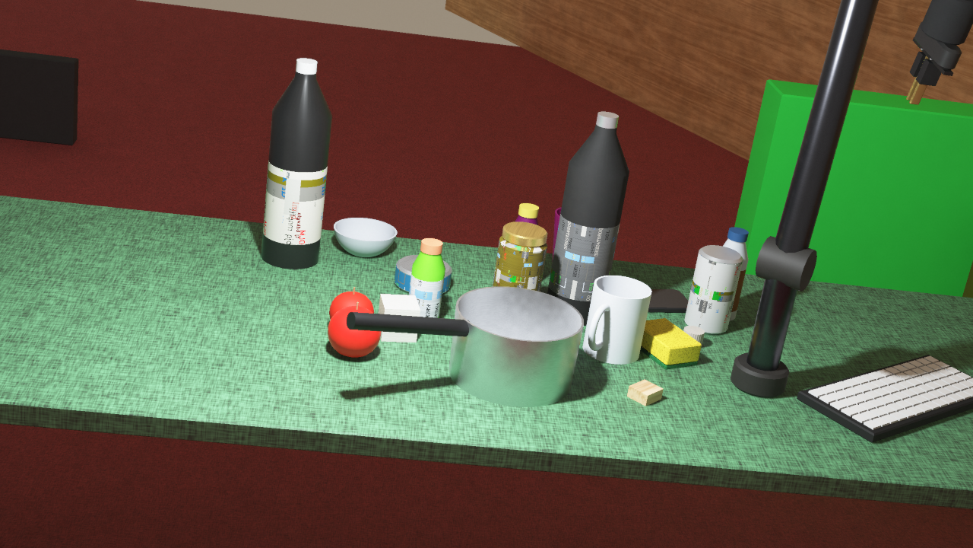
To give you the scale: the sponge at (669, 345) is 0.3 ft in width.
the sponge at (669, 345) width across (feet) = 0.3
